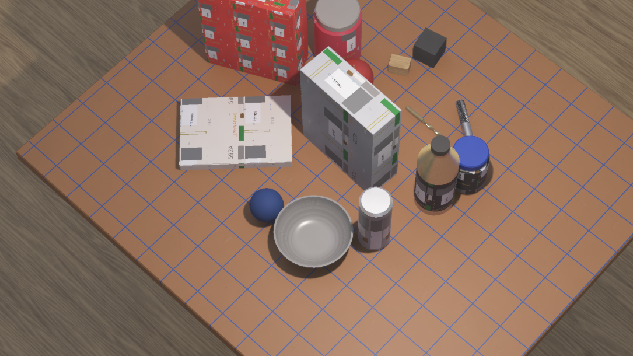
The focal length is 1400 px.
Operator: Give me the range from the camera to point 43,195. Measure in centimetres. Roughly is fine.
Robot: Looks like 319 cm.
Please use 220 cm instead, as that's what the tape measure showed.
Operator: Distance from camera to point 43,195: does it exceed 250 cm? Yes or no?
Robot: no
